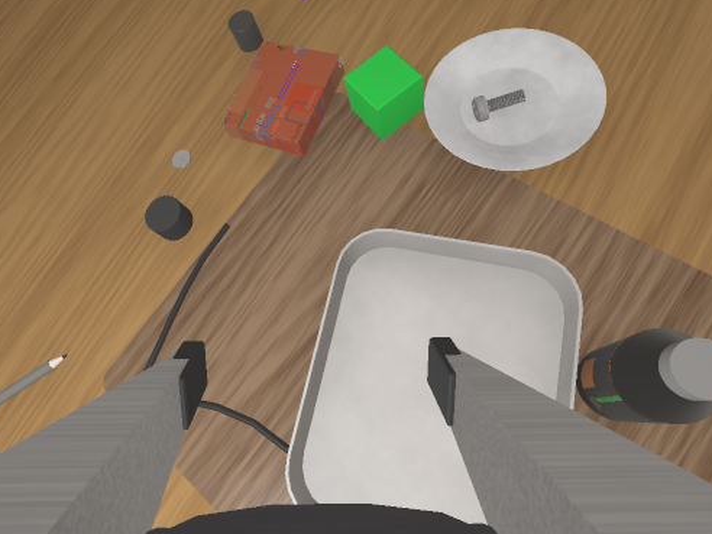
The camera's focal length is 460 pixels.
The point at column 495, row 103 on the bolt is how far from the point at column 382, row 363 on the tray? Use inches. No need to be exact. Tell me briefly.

10 inches

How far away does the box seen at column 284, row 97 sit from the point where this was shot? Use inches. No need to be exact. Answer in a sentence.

It's 18 inches away.

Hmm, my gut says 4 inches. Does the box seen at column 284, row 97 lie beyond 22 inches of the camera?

no

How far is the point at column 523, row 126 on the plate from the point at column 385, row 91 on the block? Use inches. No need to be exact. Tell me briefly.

5 inches or so.

